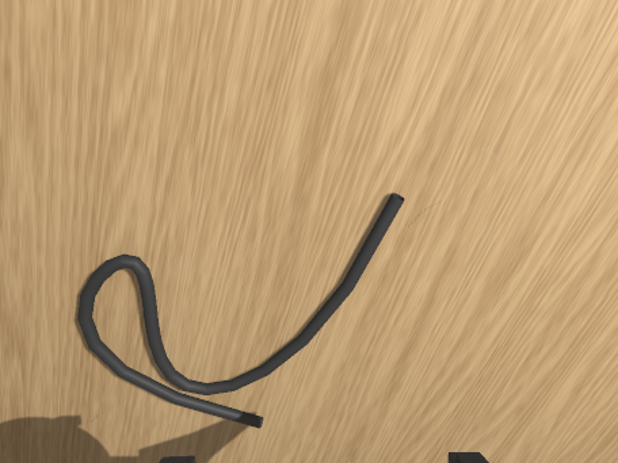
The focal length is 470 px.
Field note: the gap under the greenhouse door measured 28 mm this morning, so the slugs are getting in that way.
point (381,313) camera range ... 216 mm
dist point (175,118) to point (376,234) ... 88 mm
